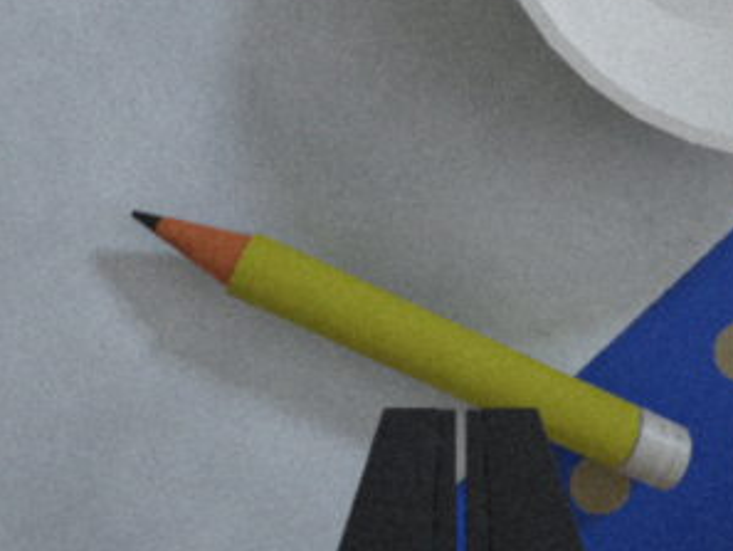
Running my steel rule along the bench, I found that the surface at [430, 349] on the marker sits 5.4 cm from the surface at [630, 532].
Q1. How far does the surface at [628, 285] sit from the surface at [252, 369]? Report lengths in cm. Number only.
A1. 7

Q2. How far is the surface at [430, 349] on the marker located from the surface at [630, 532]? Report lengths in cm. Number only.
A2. 5.4

